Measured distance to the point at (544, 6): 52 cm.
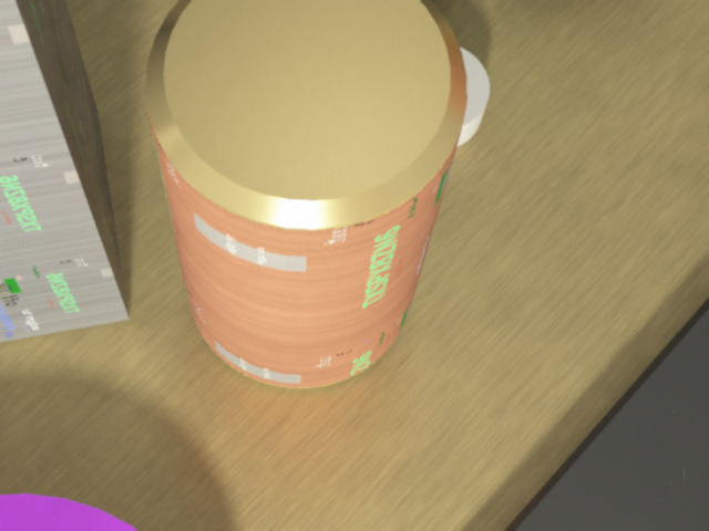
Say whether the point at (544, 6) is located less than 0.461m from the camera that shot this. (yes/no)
no
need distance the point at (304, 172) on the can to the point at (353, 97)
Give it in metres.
It comes to 0.025m.
